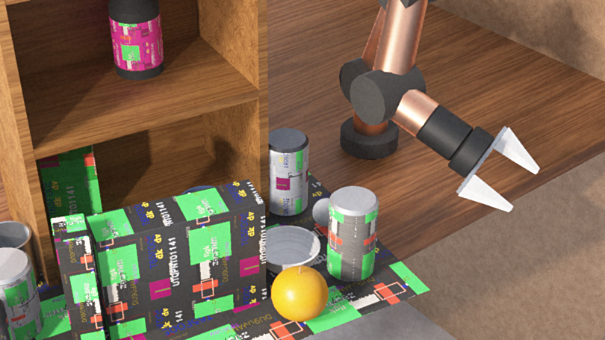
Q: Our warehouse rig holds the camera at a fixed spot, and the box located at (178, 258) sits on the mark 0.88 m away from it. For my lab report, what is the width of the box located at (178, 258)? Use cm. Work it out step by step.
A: Distance ≈ 88.0 cm (as stated)
Endpoints: (95, 278), (264, 240)
Size in the image = √((264 - 95)² + (278 - 240)²) = 173 px
Focal length ≈ 940 px
True size = distance × size in the image / focal length = 88.0 × 173 / 940 = 16.2 cm
